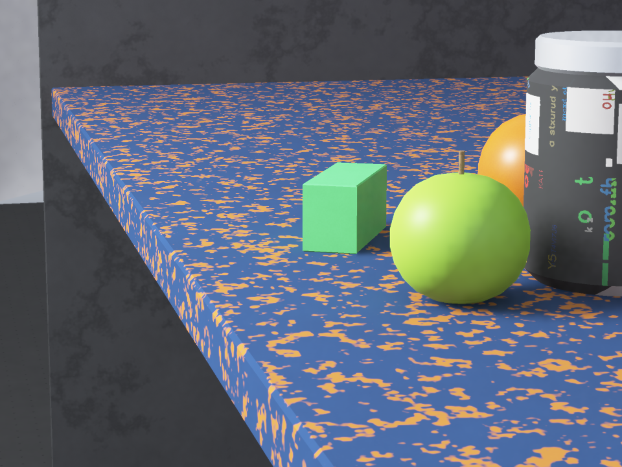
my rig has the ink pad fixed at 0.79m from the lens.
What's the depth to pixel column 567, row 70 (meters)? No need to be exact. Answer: I'd estimate 0.7m.
